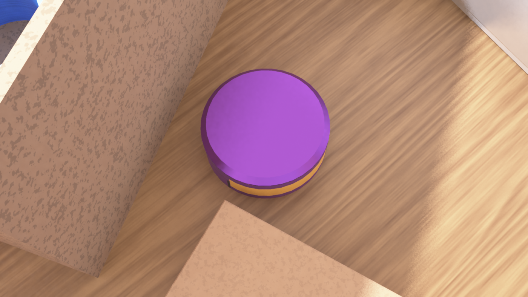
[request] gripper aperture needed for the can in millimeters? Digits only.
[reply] 83
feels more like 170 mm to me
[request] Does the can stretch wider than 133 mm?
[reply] no
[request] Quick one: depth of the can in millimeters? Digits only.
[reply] 329
